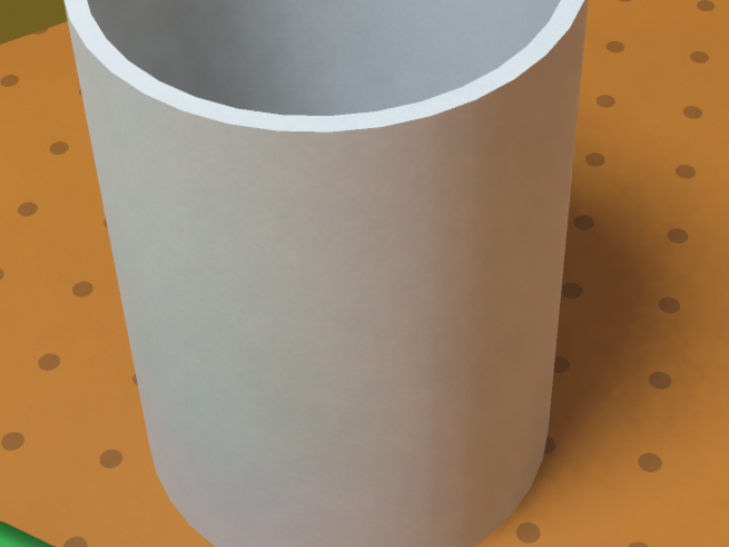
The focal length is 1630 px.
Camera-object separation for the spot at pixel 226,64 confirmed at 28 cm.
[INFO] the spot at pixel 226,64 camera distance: 28 cm
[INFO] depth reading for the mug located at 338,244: 22 cm
